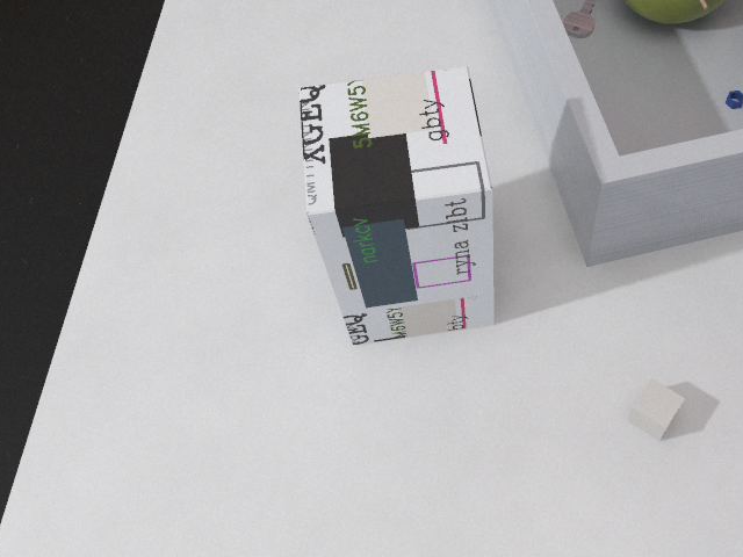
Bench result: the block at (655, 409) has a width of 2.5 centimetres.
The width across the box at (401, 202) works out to 9.9 centimetres.
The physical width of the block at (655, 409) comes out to 2.5 centimetres.
